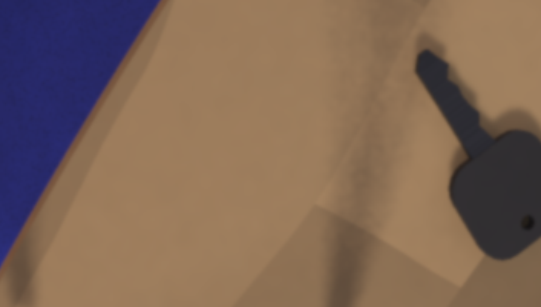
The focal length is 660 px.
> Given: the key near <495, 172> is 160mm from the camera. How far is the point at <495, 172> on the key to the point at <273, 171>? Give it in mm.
56
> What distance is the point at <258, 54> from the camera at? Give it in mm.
158
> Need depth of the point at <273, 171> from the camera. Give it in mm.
161
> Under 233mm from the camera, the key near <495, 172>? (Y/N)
Y
